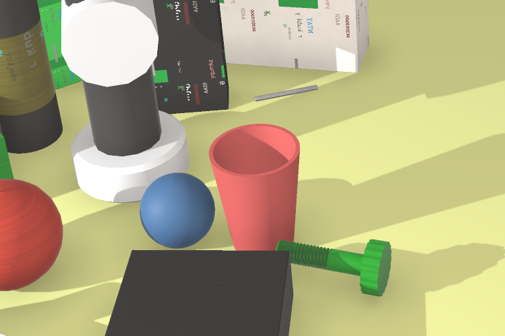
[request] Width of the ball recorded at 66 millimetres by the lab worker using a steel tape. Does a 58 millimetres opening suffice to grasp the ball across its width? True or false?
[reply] false
